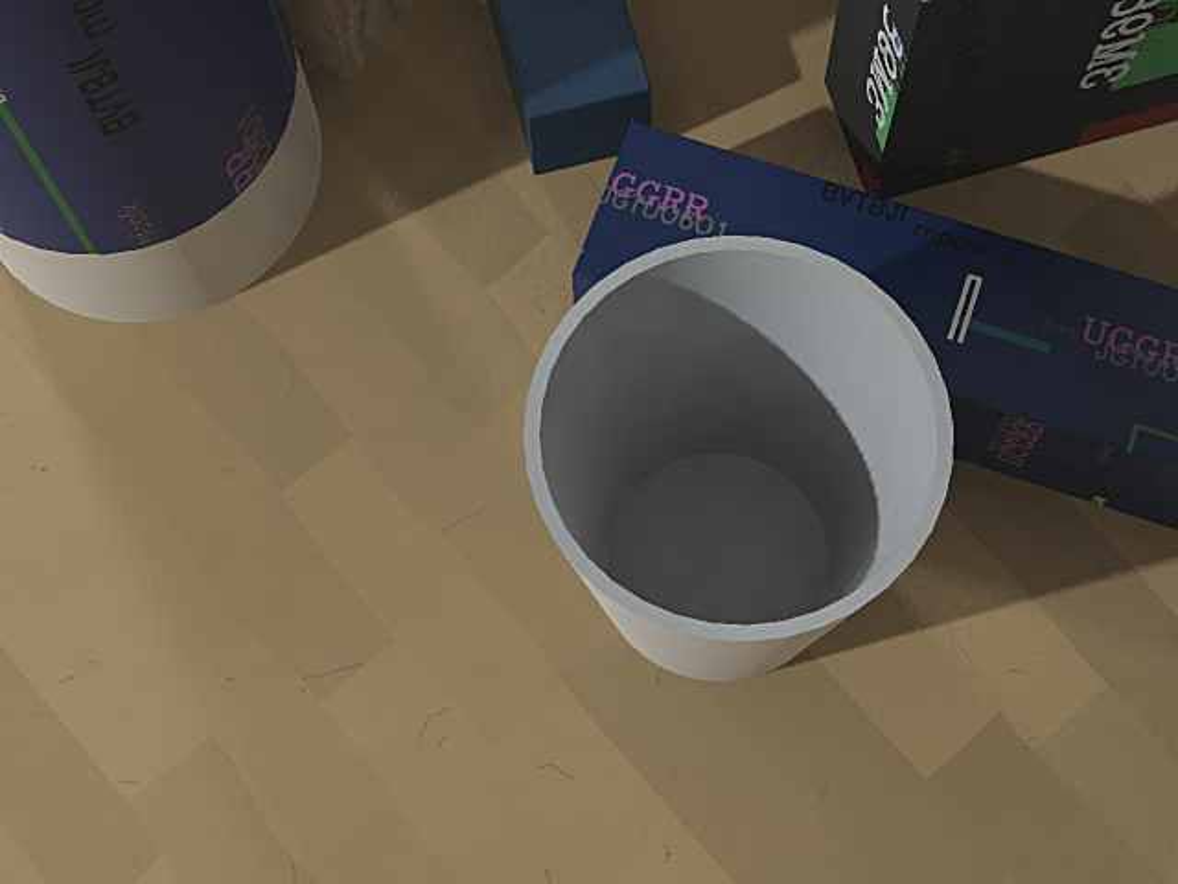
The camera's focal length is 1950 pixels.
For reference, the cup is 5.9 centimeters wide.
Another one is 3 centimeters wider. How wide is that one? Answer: 8.9 centimeters
